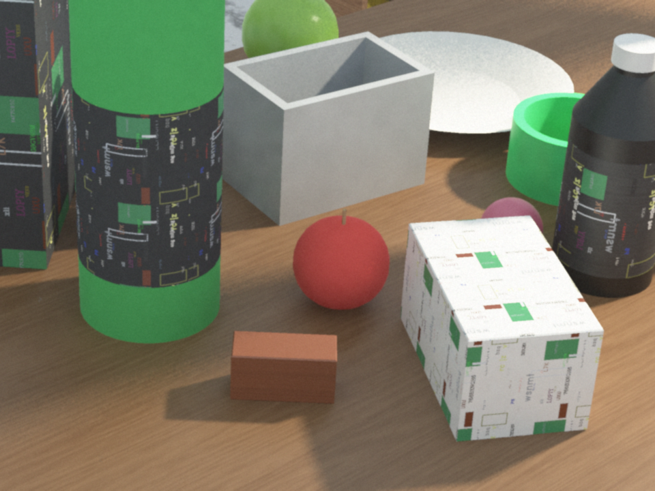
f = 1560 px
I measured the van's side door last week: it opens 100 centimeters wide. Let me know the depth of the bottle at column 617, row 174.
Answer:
97 centimeters.
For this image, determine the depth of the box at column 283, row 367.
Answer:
89 centimeters.
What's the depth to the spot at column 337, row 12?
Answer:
284 centimeters.
